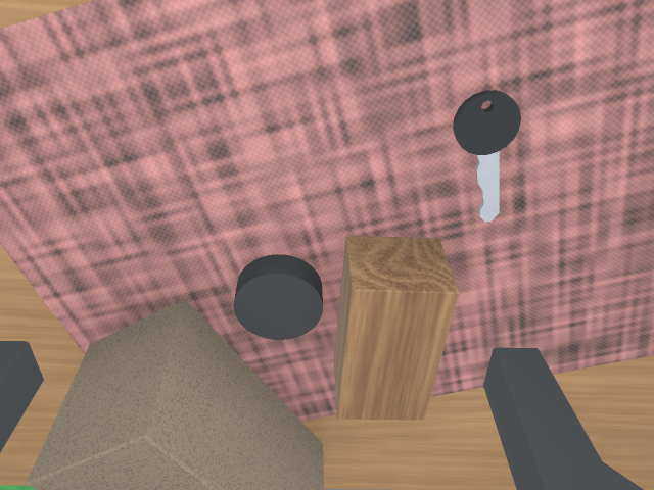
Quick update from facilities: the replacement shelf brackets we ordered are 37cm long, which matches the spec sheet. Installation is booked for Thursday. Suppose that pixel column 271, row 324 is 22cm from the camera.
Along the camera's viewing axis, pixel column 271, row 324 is 22cm out.
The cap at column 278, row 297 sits 21cm from the camera.
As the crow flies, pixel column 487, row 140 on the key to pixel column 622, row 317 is 12cm.
